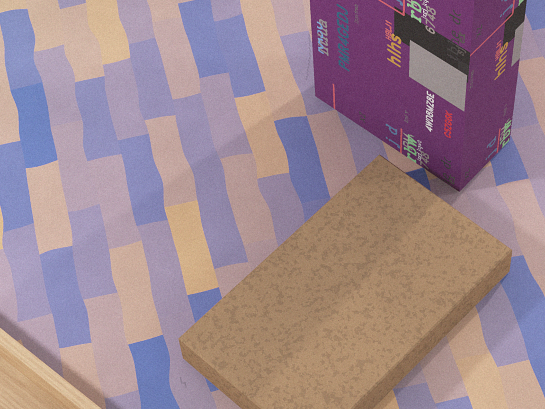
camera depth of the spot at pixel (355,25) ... 70.3 centimetres
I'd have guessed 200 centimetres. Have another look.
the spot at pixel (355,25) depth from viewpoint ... 70.3 centimetres
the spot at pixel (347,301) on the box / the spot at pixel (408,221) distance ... 5.2 centimetres
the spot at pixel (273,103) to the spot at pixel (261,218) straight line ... 7.1 centimetres
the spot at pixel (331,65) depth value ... 74.4 centimetres
